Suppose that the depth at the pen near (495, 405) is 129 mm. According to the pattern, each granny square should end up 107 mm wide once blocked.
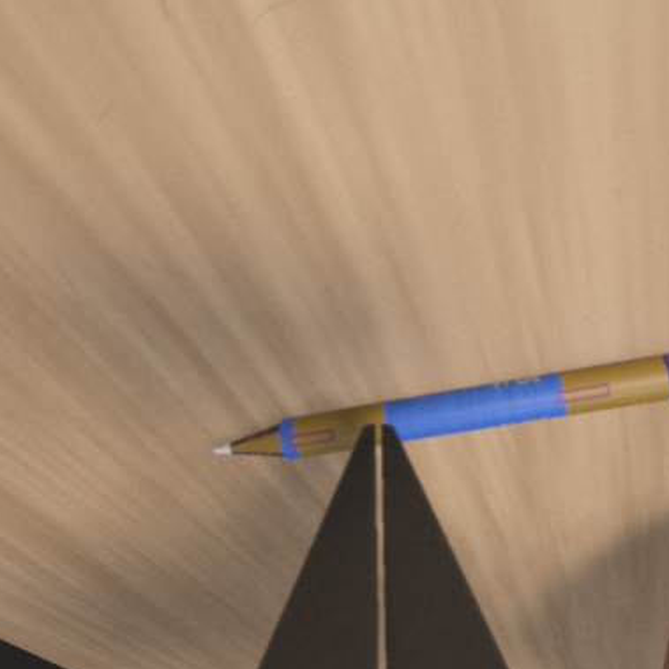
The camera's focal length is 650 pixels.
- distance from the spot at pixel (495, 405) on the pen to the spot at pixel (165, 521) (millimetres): 102
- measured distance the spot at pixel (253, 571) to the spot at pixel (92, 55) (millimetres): 161
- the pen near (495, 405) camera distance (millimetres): 129
